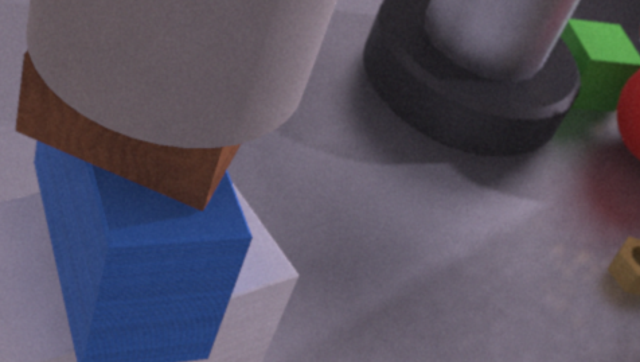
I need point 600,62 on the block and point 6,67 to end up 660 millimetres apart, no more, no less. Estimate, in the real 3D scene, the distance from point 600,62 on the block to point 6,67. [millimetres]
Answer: I get 324 millimetres.
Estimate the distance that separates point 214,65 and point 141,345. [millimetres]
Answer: My estimate is 81 millimetres.
